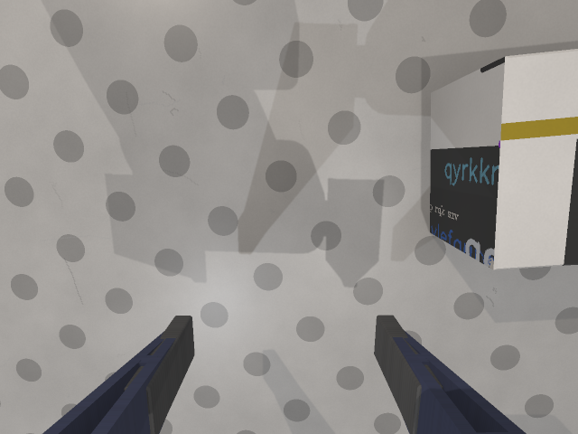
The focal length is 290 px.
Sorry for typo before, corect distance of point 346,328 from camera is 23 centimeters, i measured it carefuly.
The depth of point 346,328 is 23 centimeters.
